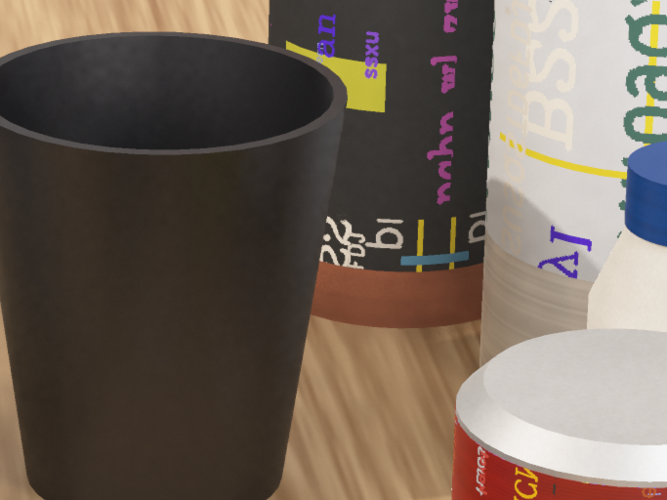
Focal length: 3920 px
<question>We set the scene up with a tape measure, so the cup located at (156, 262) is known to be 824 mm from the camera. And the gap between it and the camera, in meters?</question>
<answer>0.824 m</answer>
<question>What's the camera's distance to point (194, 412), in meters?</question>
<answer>About 0.843 m</answer>
